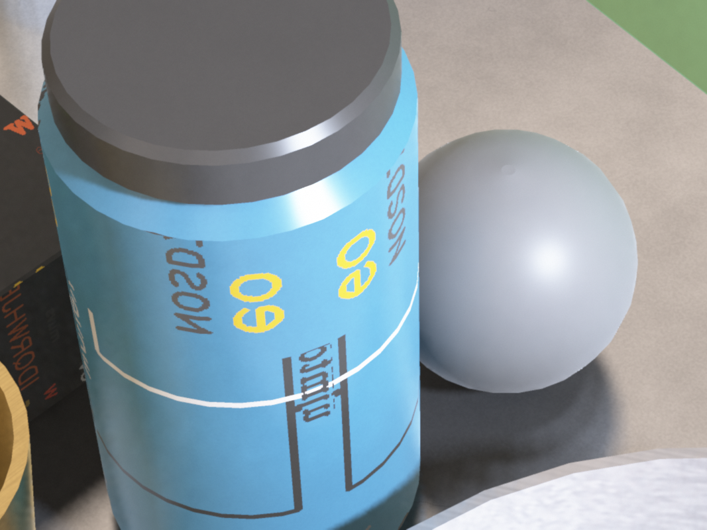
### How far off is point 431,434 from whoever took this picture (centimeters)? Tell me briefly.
Somewhere near 56.5 cm.

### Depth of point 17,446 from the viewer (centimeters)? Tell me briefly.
43 cm from the camera.

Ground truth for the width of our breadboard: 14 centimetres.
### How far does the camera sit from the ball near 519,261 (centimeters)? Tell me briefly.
Depth: 52.5 cm.

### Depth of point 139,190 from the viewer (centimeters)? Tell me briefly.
43 cm, roughly.

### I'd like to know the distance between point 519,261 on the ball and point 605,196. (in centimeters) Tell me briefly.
Straight line: 3.2 cm.

